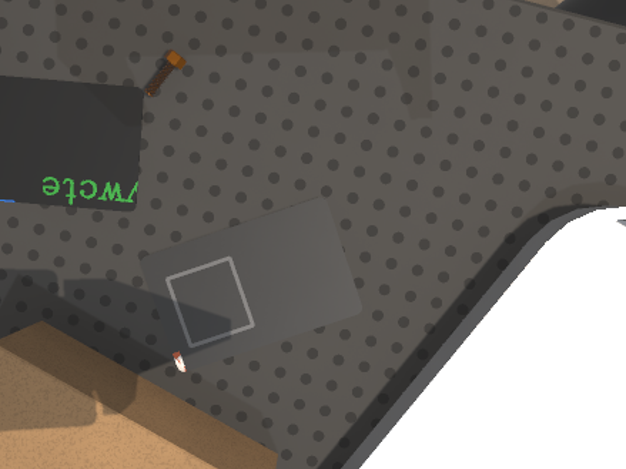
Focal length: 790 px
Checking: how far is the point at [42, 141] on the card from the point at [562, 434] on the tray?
0.261 metres.
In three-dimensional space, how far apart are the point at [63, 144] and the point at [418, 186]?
0.155 metres.
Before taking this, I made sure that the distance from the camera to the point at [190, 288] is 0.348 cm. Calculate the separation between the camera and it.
Roughly 0.348 metres. The 0.348 cm figure must have the wrong number or unit.
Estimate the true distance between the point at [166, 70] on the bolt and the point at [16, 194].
0.085 metres.
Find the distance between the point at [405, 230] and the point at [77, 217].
0.143 metres.
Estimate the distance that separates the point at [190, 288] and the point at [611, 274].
0.183 metres.
